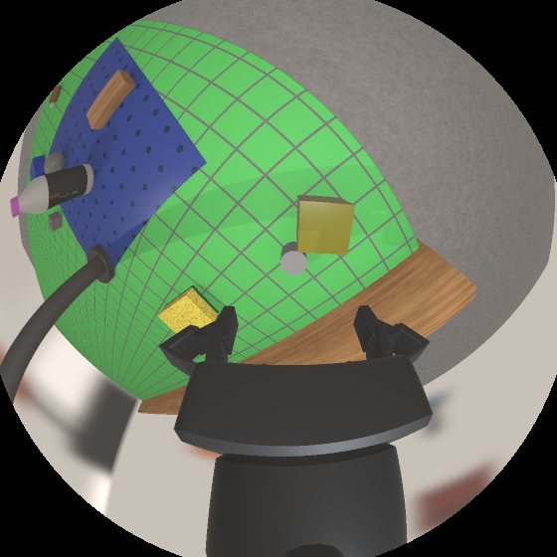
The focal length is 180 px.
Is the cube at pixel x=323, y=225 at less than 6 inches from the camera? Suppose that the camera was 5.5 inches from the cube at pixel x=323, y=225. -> yep
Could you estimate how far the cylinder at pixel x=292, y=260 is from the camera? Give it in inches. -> It's 7.1 inches away.
